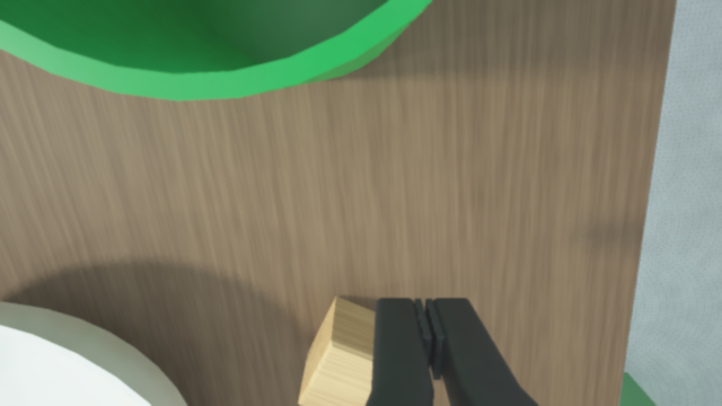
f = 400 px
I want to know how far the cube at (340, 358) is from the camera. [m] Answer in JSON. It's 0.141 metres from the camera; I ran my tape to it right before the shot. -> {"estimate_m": 0.141}
